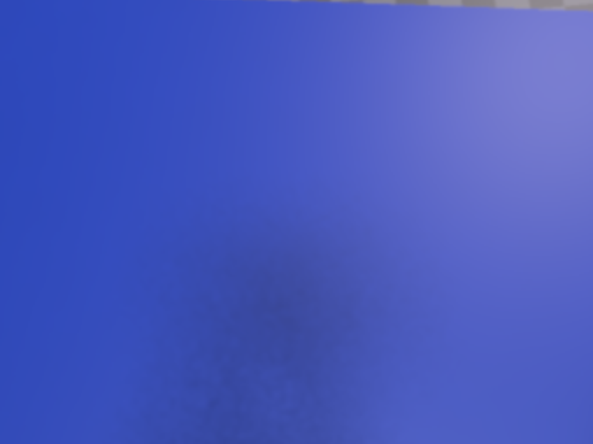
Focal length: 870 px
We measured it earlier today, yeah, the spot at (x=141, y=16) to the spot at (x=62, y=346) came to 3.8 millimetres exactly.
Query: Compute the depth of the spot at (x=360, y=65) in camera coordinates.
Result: roughly 360 millimetres
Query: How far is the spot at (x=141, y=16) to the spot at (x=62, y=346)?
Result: I think there's been a mix-up: it looks like 147 millimetres, not 3.8 millimetres.
